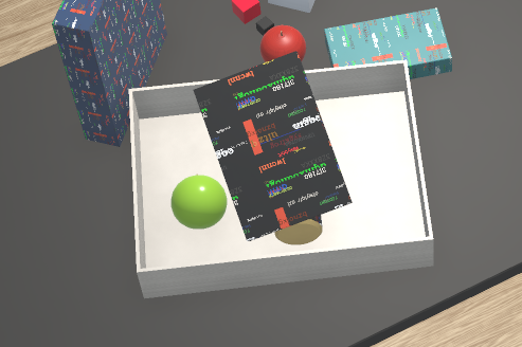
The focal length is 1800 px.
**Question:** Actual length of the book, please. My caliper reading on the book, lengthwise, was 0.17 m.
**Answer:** 0.17 m

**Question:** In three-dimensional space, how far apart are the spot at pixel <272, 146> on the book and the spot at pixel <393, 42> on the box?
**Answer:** 0.23 m

